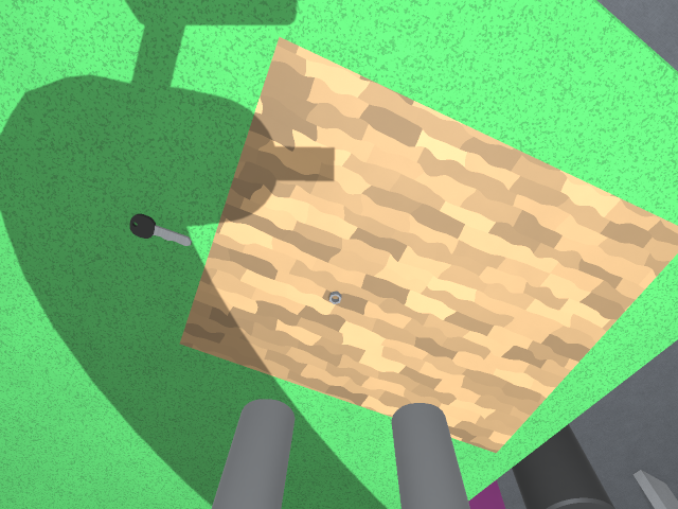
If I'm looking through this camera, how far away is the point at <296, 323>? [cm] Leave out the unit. 38.4
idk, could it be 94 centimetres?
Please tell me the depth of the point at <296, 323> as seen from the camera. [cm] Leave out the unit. 38.4
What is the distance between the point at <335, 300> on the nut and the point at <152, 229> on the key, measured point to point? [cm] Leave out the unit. 16.1
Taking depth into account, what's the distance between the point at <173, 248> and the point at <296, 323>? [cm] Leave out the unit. 12.4
